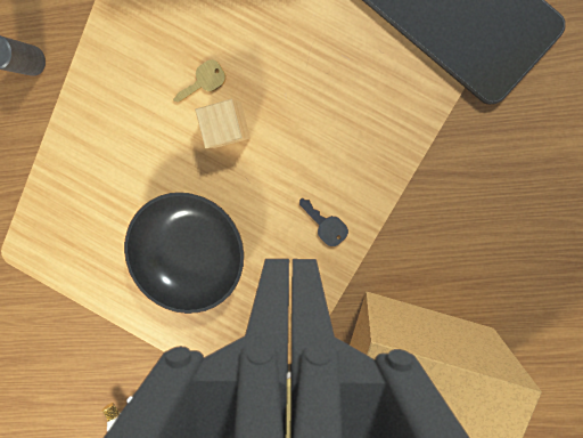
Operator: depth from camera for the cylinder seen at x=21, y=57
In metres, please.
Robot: 0.341
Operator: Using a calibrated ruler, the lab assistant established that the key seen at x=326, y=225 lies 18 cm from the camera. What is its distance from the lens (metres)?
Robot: 0.18
